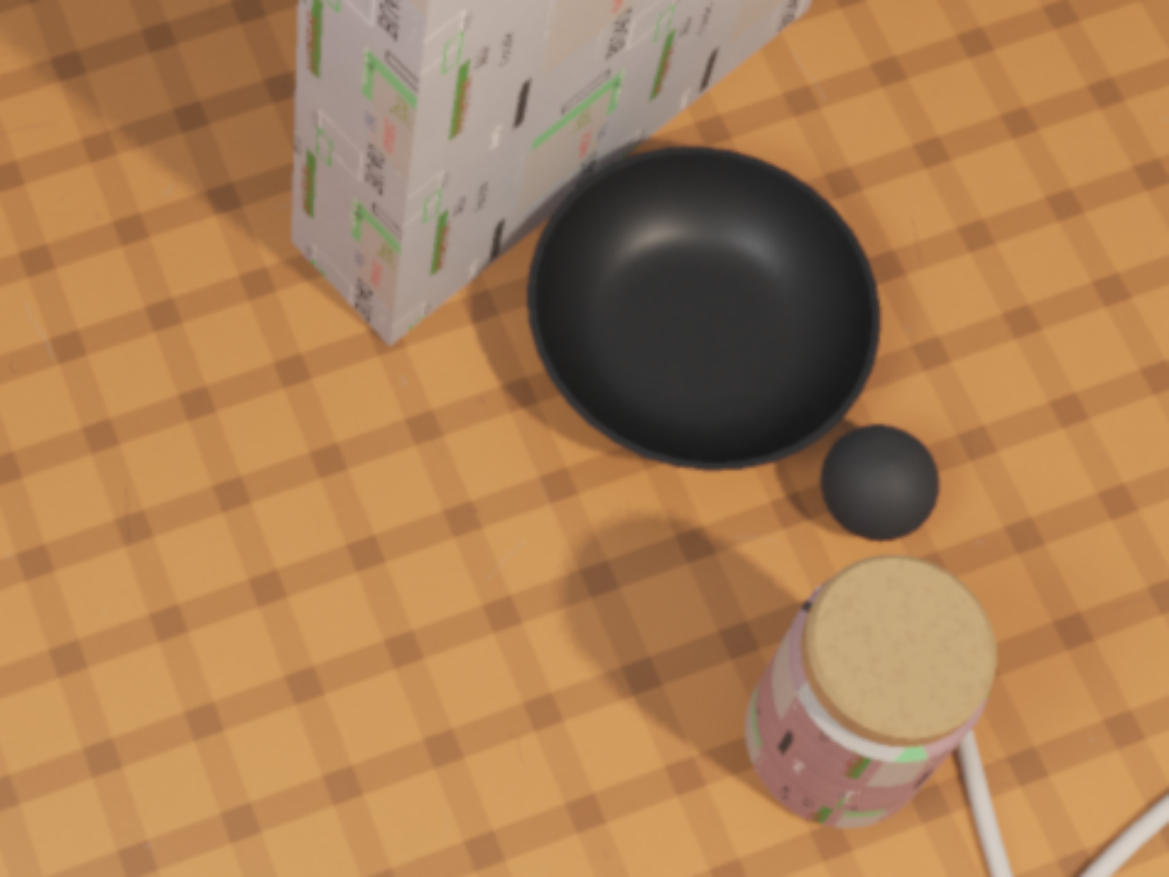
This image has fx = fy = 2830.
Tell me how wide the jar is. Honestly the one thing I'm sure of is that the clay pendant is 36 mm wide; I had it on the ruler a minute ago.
The width of the jar is 59 mm.
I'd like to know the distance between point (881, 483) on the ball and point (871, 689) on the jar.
Taking depth into account, point (881, 483) on the ball and point (871, 689) on the jar are 119 mm apart.
